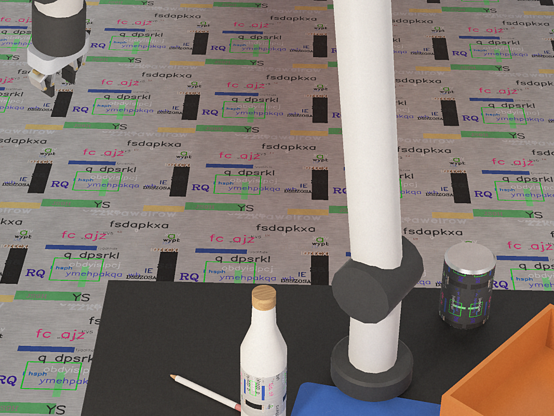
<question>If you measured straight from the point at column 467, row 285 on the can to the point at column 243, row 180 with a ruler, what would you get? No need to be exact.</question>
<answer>1.5 metres</answer>
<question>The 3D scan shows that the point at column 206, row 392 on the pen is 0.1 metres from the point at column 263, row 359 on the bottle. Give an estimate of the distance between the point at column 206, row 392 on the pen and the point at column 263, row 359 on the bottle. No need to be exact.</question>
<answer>0.1 metres</answer>
